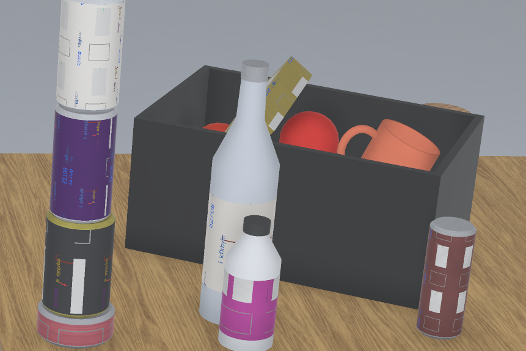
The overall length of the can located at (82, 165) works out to 0.4 ft.
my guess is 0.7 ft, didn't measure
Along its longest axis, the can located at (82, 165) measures 0.4 ft.
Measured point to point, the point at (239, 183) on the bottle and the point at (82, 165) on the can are 0.6 ft apart.
